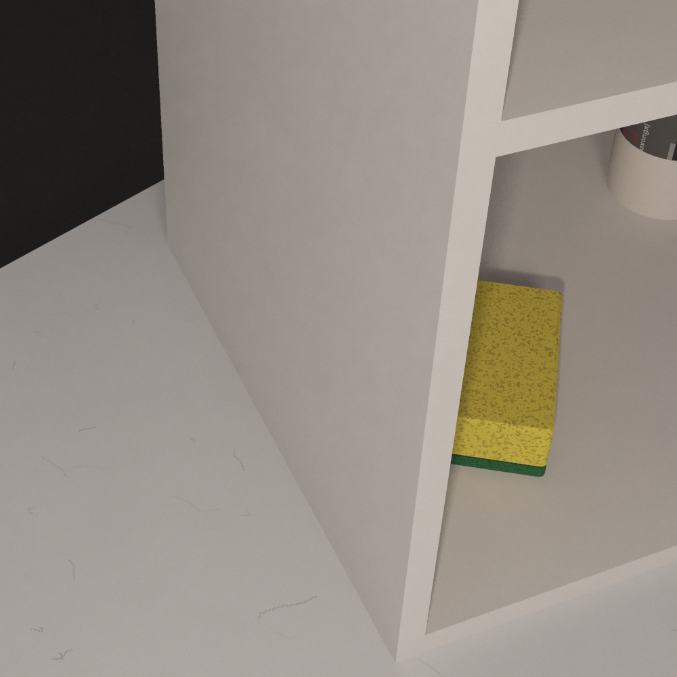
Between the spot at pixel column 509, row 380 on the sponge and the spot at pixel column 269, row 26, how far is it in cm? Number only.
20.6
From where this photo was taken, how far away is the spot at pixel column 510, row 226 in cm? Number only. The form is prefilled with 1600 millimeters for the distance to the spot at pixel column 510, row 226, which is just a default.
76
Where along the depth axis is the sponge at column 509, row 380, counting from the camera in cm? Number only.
62.8
